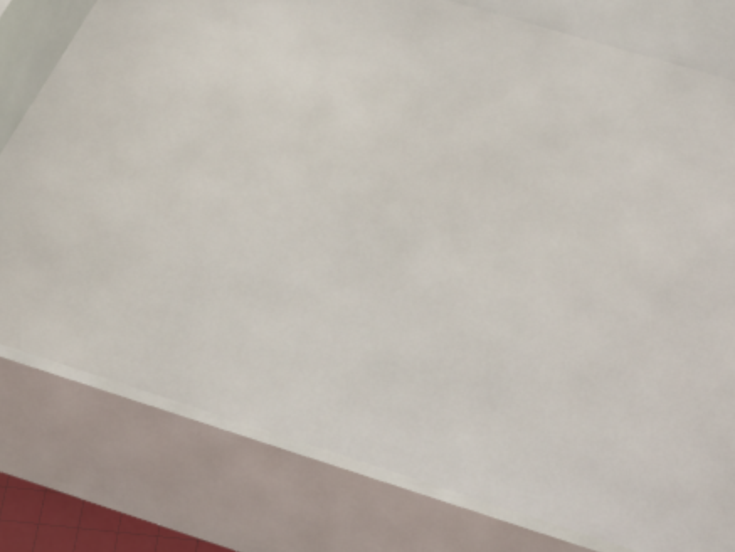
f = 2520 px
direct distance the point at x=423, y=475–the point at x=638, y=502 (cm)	6.3
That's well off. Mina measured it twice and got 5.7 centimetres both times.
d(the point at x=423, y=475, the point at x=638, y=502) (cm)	5.7
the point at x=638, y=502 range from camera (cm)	66.6
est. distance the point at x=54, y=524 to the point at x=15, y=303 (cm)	7.3
